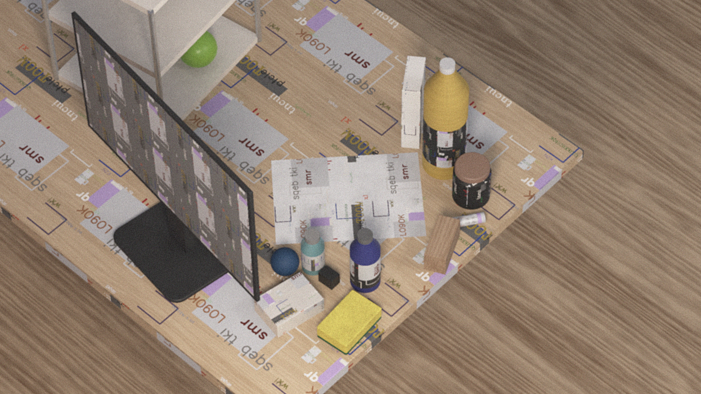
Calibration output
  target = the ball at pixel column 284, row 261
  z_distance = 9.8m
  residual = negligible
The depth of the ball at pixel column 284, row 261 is 9.8m.
